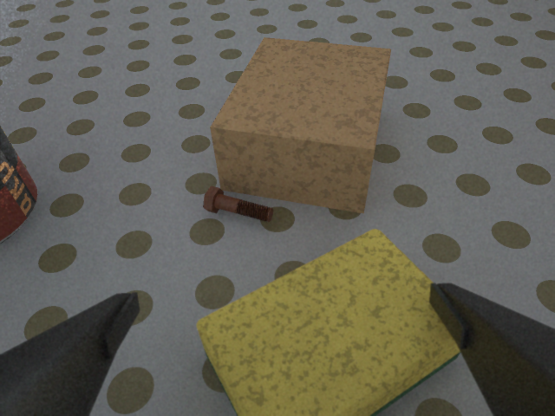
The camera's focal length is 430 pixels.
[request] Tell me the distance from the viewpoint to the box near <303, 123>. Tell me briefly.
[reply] It's roughly 20.9 centimeters from the lens.
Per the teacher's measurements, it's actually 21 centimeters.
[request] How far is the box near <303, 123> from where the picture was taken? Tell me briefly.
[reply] 21 centimeters.
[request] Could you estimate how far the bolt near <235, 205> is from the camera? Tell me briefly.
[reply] 22.2 centimeters from the camera.
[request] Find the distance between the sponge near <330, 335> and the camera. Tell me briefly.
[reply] 15.4 centimeters.
